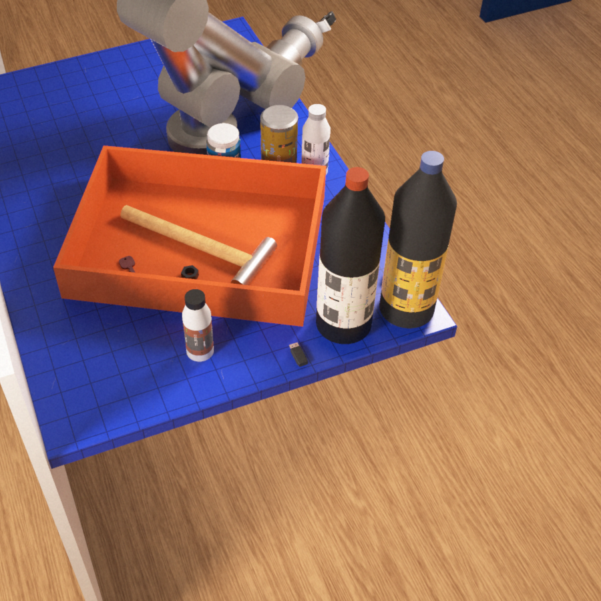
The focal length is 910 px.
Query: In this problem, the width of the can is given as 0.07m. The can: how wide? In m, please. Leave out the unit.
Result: 0.07
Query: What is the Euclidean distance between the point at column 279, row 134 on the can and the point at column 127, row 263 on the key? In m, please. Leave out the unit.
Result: 0.38
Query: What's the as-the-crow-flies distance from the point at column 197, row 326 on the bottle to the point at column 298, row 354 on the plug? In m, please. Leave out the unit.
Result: 0.18
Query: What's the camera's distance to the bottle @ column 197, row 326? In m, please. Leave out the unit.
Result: 1.46
